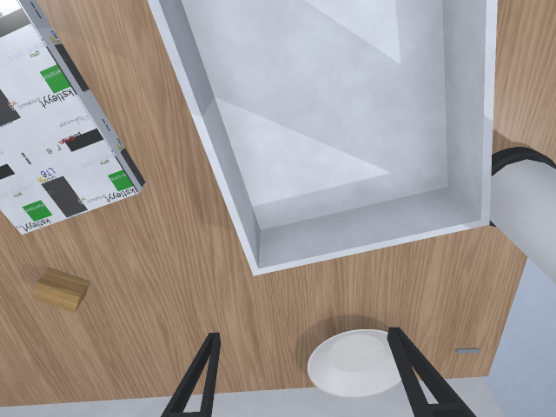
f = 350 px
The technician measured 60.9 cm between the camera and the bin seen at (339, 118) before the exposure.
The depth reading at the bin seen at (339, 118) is 60.9 cm.
